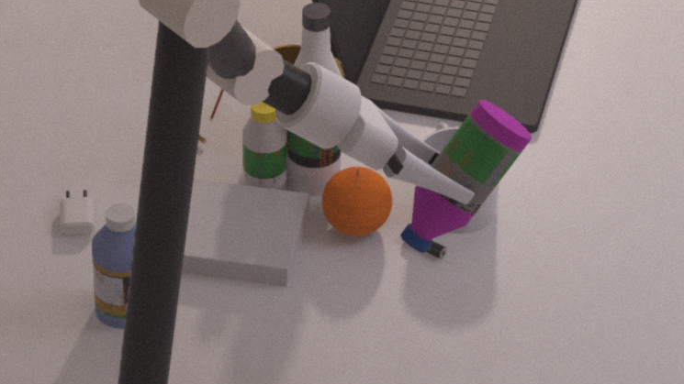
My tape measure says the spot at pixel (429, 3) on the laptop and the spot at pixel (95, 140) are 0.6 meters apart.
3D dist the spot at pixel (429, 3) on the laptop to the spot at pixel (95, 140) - 0.6 meters
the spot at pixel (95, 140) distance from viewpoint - 3.8 meters
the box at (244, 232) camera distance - 3.6 meters
